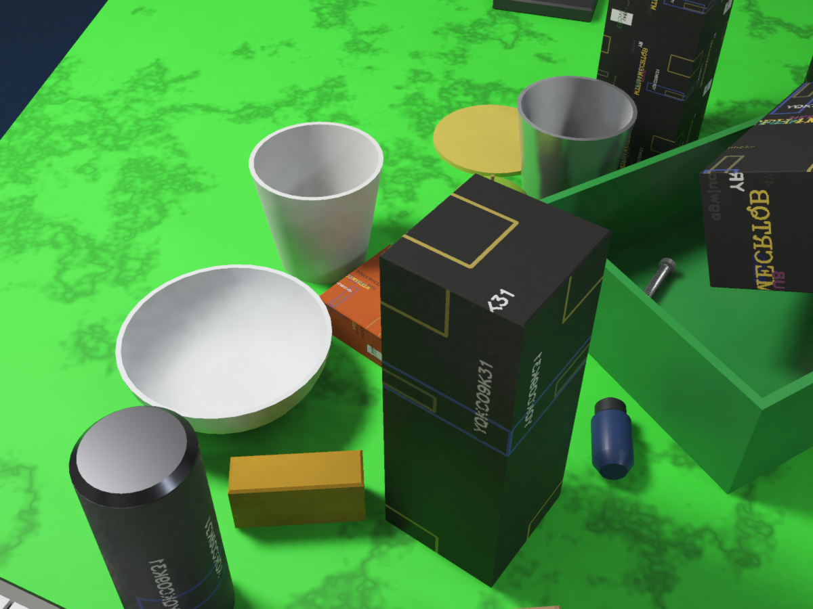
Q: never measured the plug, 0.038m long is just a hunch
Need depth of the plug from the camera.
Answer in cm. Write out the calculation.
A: Physical size ≈ 5.0 cm
Opposite edges: (610, 397), (613, 479)
Apparent size = sqrt((613 - 610)^2 + (479 - 397)^2) = 82 px
Focal length ≈ 950 px
Distance from the camera = focal length * physical size / apparent size = 950 * 5.0 / 82 = 57.9 cm
